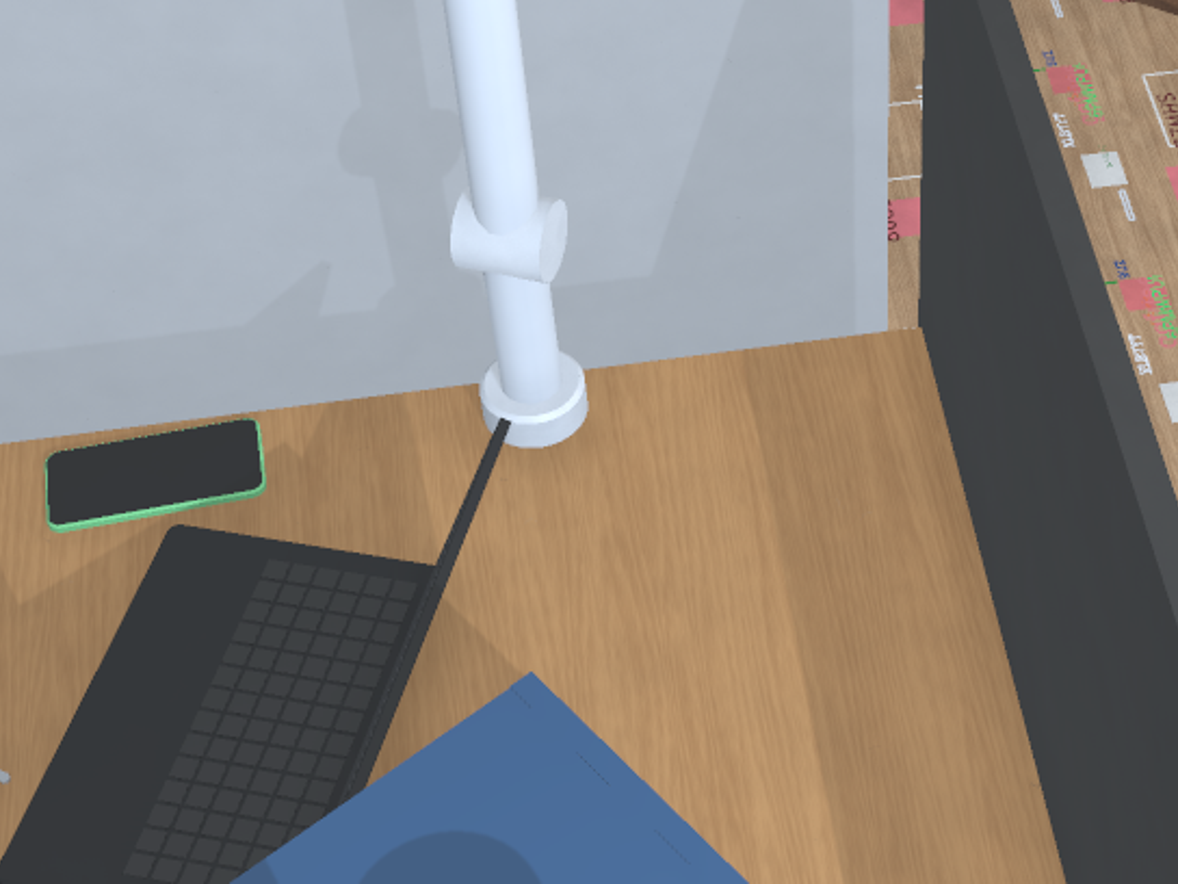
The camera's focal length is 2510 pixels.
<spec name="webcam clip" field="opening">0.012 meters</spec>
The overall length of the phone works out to 0.16 meters.
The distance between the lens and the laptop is 1.71 meters.
